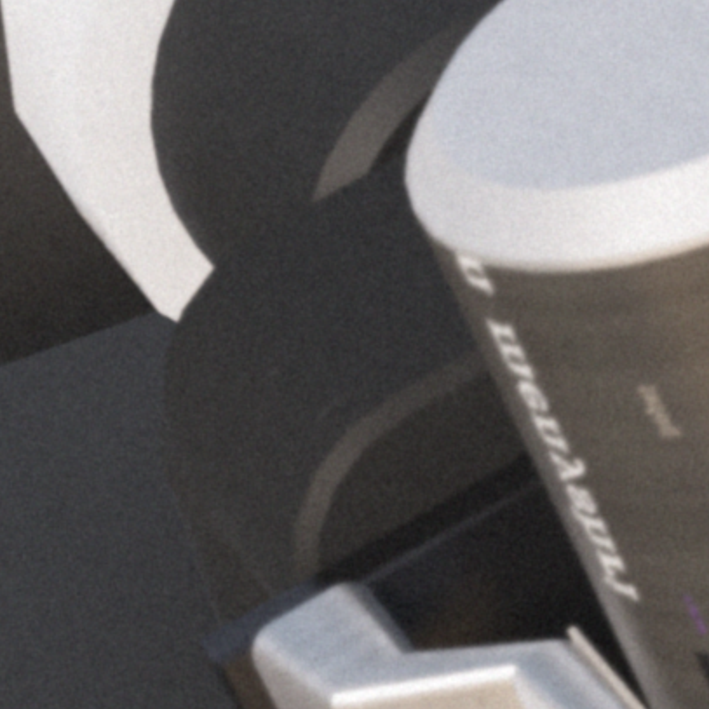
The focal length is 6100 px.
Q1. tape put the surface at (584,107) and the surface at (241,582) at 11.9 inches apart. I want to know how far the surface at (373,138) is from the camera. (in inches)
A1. 19.8 inches

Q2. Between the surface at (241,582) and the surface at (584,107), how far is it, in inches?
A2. 11.9 inches

